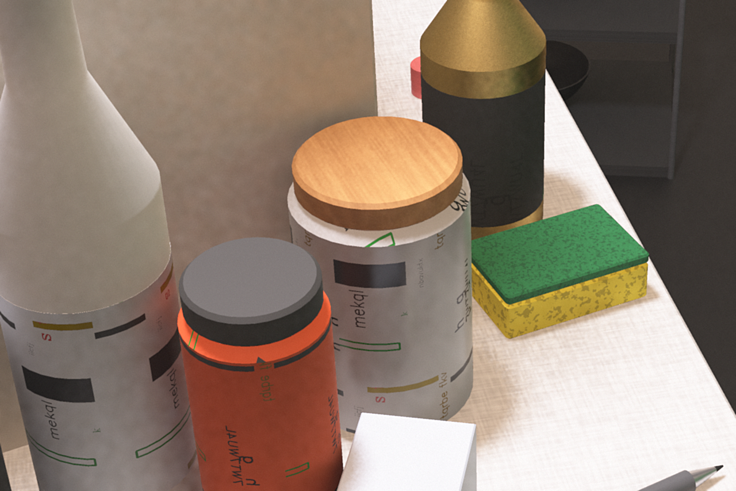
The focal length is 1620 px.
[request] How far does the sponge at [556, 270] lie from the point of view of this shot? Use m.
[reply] about 0.863 meters
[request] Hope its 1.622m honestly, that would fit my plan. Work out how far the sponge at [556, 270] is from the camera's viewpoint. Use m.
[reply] about 0.863 meters
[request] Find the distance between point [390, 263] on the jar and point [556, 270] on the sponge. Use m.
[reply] about 0.155 meters
